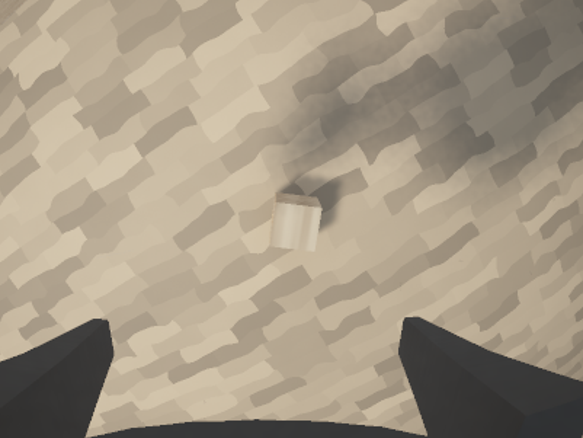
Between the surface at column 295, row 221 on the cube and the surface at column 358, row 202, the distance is 1.4 in.
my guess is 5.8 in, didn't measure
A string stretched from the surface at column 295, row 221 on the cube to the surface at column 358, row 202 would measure 1.4 in.
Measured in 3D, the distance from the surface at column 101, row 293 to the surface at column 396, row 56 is 7.5 in.
